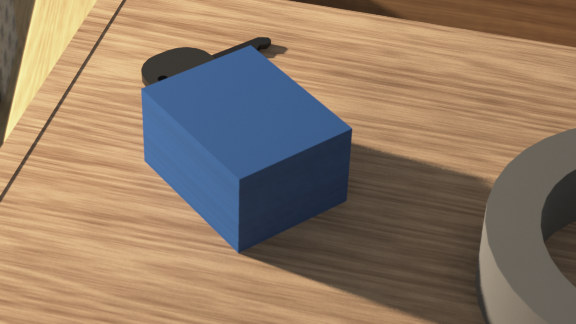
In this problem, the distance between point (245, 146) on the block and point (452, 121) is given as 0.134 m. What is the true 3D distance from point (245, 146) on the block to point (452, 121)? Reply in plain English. A straight line from point (245, 146) on the block to point (452, 121) would be 0.134 m long.
